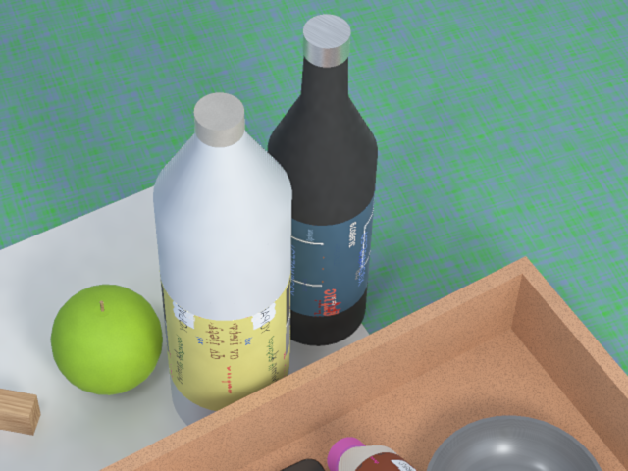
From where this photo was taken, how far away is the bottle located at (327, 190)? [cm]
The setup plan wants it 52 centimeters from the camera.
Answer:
It's roughly 109.3 centimetres from the lens.
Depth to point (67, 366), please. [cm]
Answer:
Looks like 116.9 centimetres.
